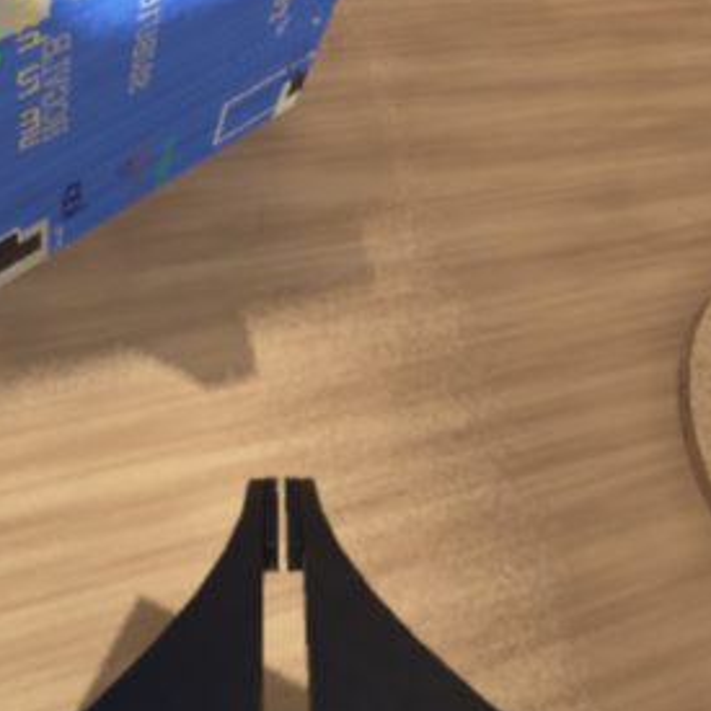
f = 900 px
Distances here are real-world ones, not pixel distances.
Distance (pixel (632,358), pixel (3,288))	4.9 inches
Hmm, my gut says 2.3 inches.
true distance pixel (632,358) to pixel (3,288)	4.9 inches
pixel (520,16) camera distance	8.6 inches
